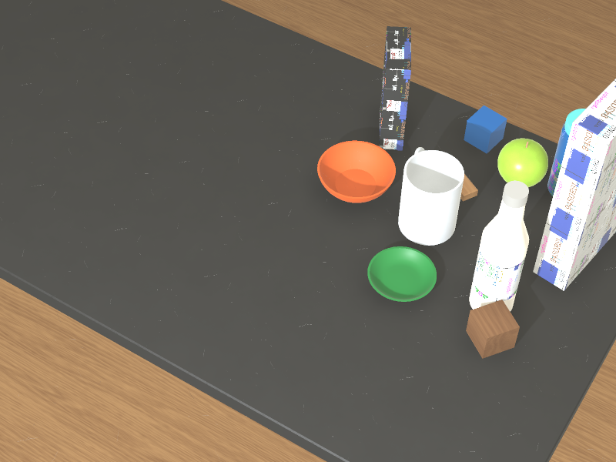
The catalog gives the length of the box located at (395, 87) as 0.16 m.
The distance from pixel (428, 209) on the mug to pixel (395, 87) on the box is 0.17 m.
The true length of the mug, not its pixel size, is 0.11 m.
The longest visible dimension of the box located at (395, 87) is 0.16 m.
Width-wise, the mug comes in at 0.07 m.
